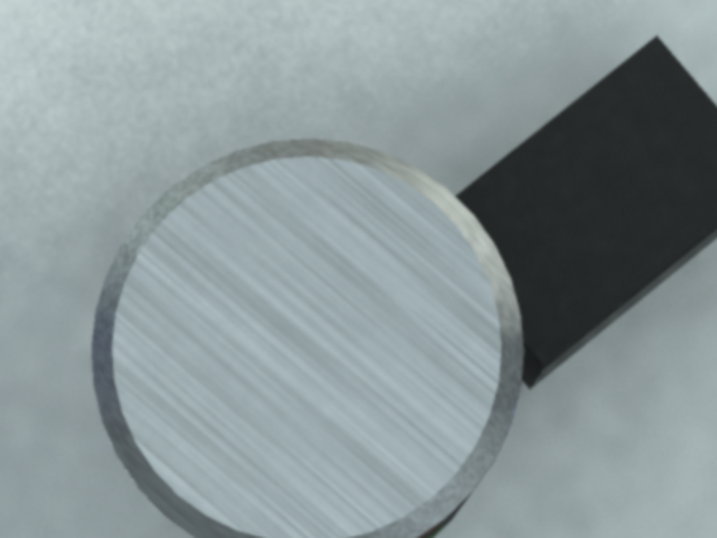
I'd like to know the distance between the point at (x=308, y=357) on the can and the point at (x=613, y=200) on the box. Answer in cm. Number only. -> 10
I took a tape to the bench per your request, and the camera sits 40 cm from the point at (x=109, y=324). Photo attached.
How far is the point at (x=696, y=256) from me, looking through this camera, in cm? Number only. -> 51.1
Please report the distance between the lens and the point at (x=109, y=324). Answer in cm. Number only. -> 40
